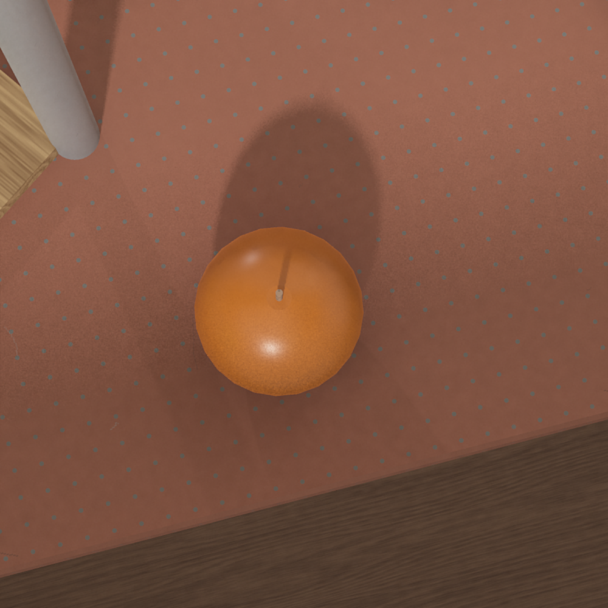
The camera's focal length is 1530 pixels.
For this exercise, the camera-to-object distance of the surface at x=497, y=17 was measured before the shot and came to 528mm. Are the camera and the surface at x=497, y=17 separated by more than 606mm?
Nope

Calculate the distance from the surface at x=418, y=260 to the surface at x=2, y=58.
It comes to 157mm.

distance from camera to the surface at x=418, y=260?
513mm.

